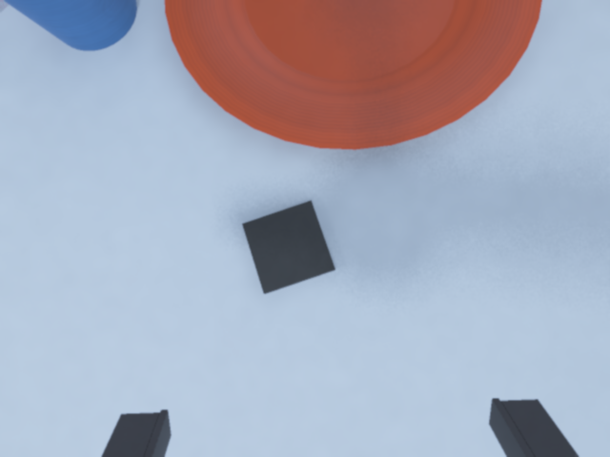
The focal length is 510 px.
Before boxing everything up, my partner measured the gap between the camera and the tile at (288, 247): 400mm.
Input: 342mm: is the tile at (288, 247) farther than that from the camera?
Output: yes
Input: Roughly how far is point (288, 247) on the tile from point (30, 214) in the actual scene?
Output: 224mm
